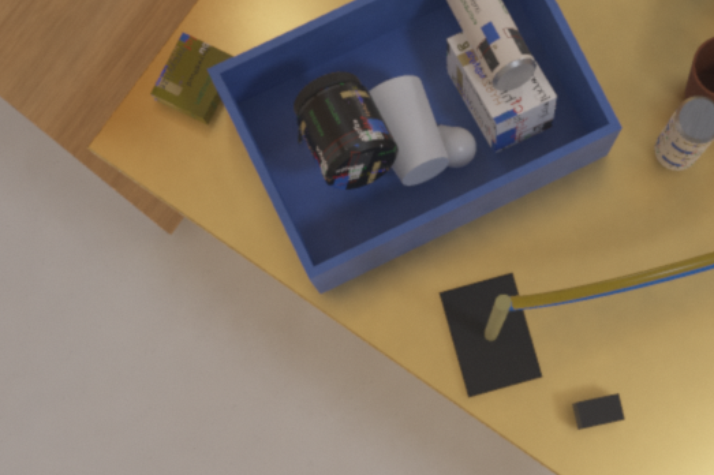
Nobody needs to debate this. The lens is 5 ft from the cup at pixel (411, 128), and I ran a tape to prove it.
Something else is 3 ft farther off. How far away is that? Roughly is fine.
8 ft

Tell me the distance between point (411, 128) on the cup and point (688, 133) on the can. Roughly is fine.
1 ft

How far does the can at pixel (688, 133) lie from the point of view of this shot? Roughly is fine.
5 ft

